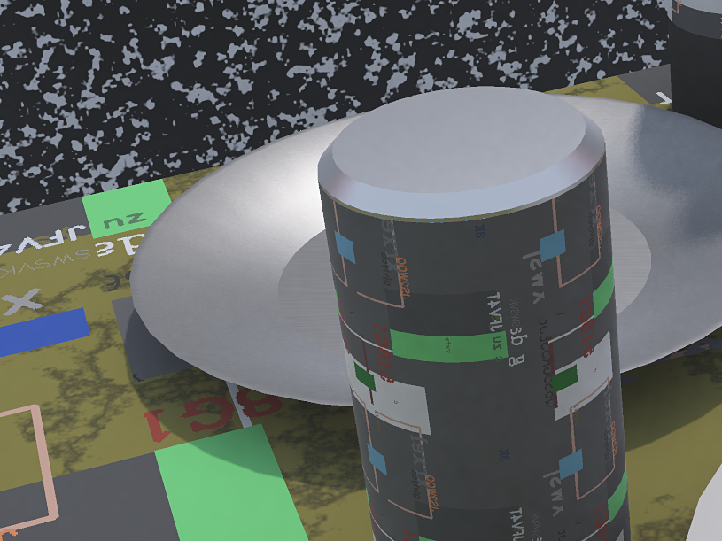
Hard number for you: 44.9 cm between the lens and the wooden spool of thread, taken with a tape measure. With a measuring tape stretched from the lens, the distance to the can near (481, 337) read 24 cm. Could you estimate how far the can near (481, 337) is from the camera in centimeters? 24 cm
